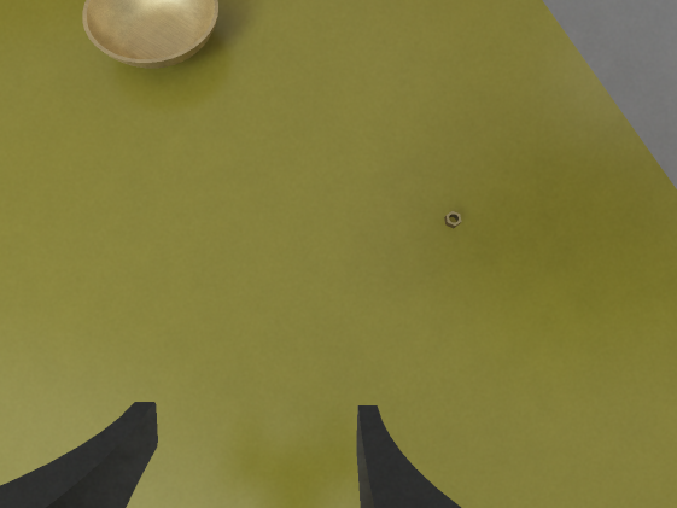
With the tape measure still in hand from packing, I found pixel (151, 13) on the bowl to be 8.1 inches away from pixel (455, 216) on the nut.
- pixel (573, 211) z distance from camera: 9.4 inches
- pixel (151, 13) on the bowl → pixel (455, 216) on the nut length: 8.1 inches
